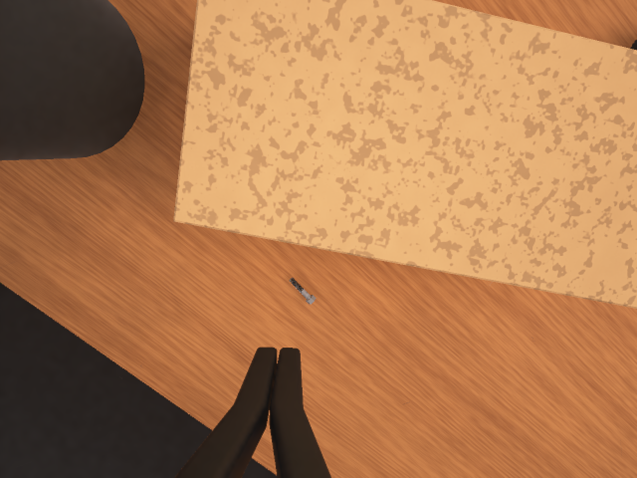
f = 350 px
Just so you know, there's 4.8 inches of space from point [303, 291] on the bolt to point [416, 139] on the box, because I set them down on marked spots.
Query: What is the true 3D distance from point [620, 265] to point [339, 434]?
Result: 7.7 inches
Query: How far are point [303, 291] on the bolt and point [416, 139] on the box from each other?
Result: 4.8 inches
